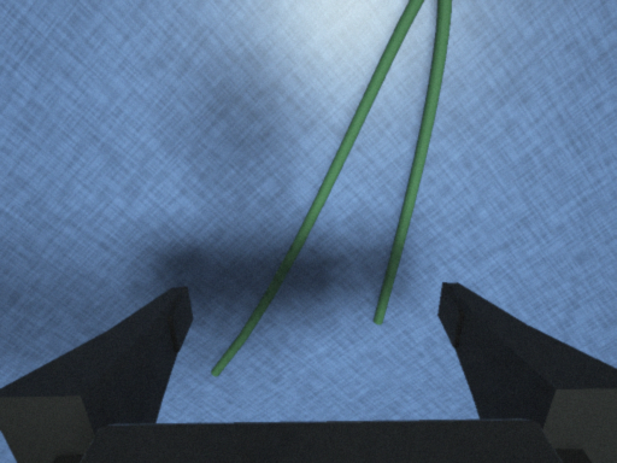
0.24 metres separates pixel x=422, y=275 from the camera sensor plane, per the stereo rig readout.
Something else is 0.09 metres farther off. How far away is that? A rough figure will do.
0.33 metres.

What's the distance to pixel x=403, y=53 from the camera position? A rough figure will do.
0.19 metres.

